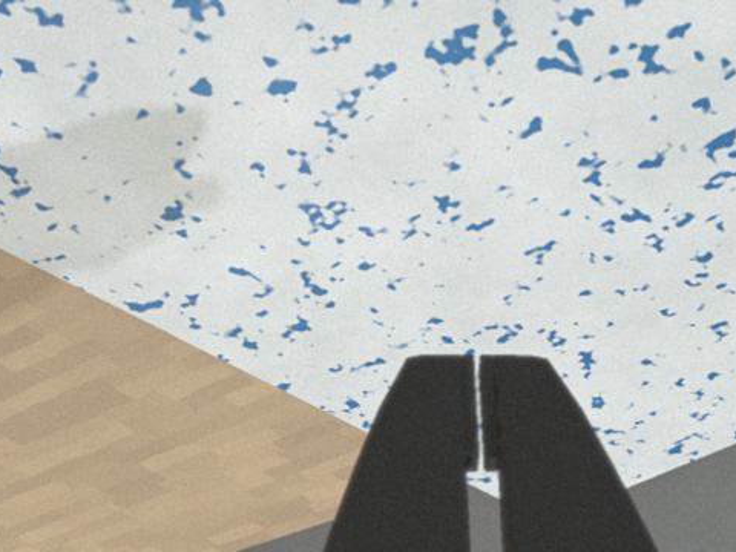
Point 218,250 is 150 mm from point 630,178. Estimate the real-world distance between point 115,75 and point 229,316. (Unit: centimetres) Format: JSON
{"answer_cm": 11.9}
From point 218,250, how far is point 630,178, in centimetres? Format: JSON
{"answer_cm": 15}
